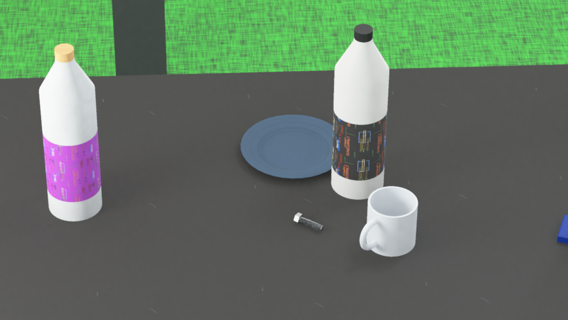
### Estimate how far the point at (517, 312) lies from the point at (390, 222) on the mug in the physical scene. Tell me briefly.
Just about 0.8 feet.

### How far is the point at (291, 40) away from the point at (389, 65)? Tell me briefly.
Just about 0.9 feet.

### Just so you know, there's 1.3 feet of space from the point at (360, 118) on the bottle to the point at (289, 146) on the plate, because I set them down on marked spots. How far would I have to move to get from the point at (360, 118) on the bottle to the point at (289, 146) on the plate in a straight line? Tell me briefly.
According to the information above, 1.3 feet.

